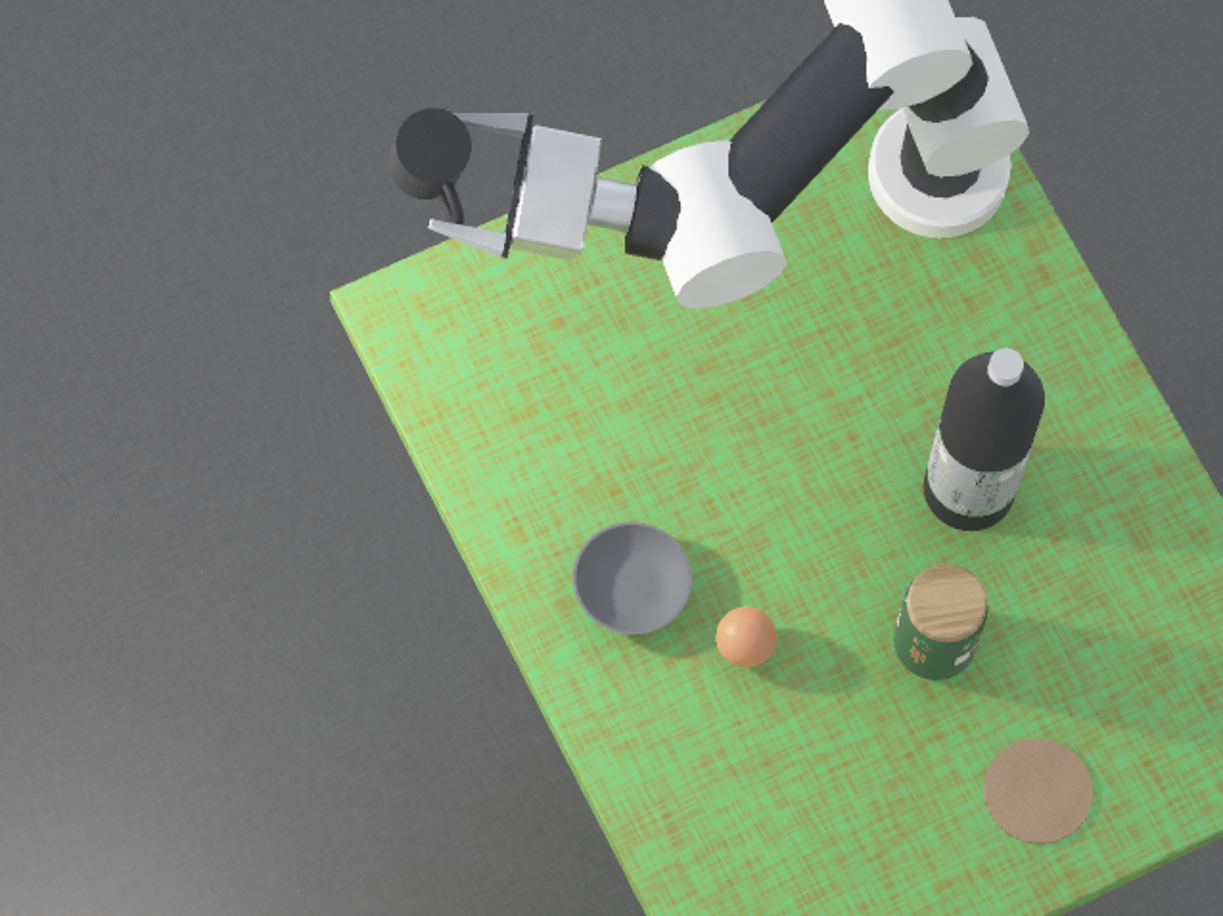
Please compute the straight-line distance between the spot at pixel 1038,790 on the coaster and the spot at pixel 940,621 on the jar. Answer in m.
0.2 meters
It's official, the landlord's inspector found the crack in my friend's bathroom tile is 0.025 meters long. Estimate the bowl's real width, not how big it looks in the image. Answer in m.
0.11 meters
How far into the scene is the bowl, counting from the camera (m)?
4.15 meters
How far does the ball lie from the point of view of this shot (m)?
4.07 meters
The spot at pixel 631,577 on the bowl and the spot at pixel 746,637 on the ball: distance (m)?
0.14 meters
